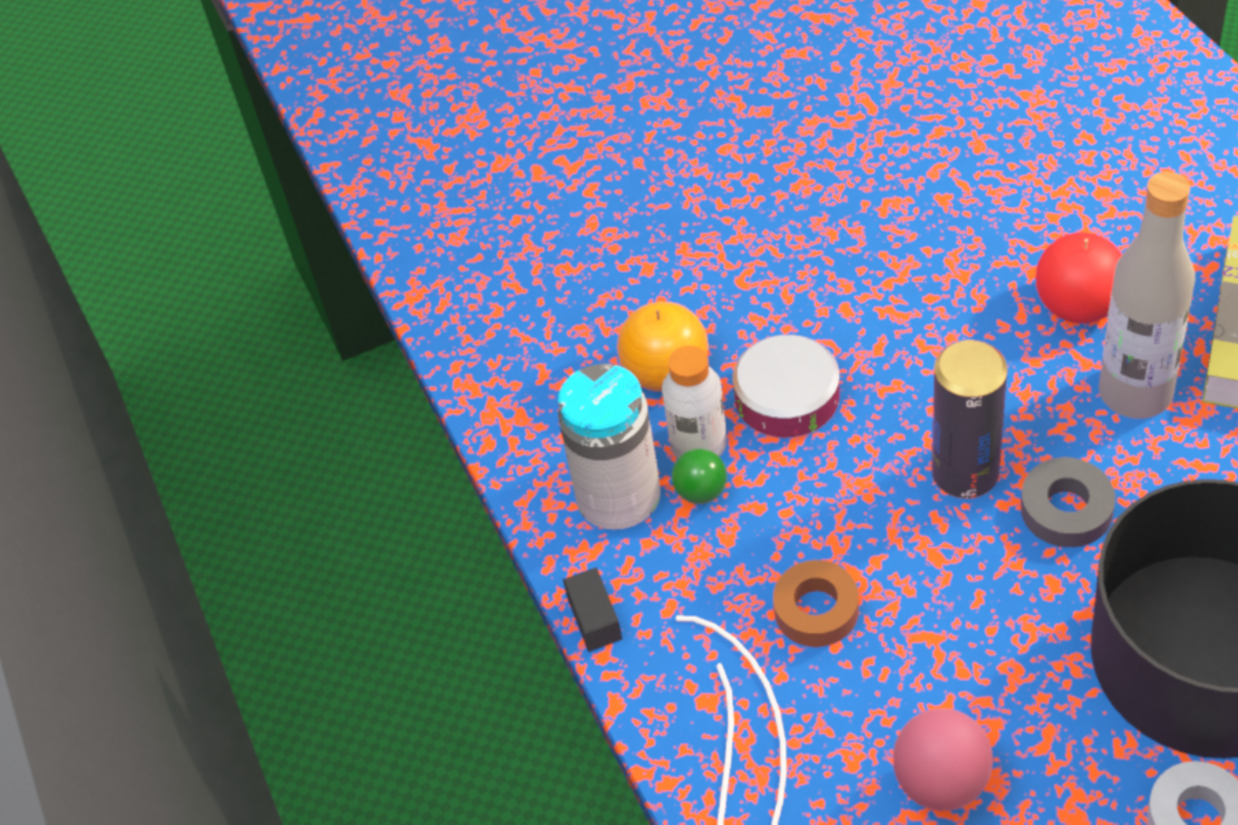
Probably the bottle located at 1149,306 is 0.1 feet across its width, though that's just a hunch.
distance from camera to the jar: 4.3 feet
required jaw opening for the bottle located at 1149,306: 0.2 feet
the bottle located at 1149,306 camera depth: 4.4 feet
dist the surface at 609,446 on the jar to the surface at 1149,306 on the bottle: 1.3 feet
